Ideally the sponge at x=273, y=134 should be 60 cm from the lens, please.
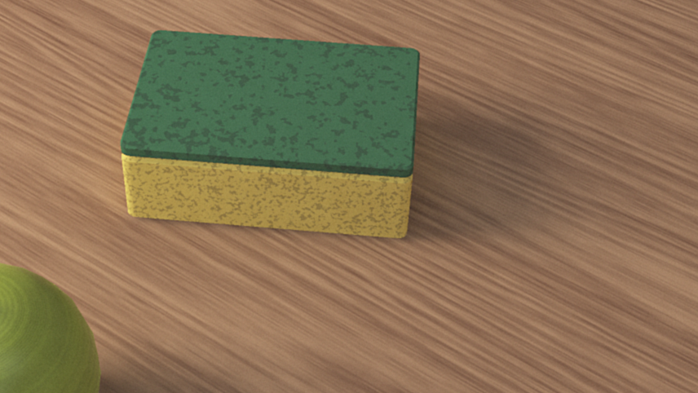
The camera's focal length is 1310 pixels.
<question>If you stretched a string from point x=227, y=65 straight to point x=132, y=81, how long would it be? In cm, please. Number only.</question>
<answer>7.1</answer>
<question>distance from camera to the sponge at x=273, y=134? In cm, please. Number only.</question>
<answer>50.5</answer>
